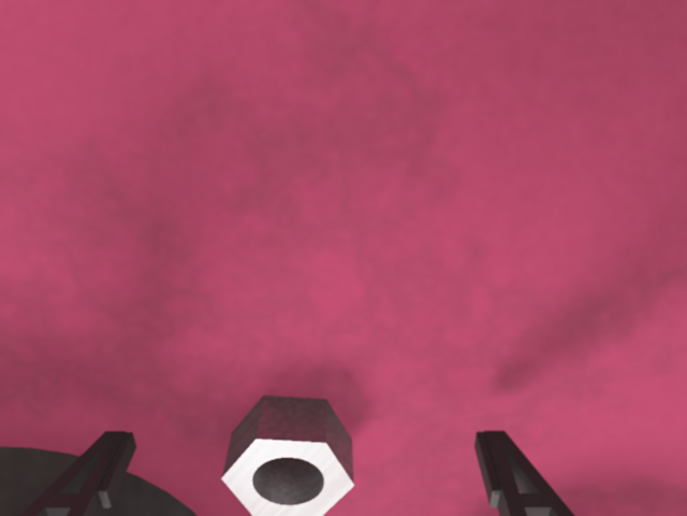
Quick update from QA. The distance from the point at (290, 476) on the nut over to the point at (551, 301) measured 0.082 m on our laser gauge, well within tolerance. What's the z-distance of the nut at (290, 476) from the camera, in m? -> 0.147 m
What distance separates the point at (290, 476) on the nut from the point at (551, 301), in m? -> 0.082 m
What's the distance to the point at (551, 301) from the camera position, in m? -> 0.128 m
